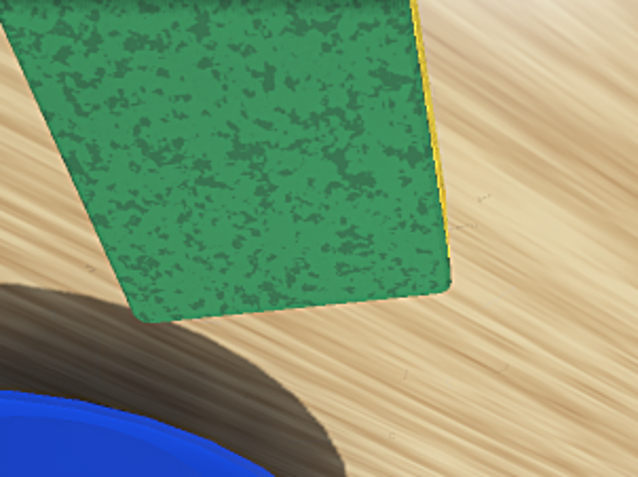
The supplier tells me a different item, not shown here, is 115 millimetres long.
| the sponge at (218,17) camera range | 146 millimetres |
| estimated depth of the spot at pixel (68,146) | 164 millimetres |
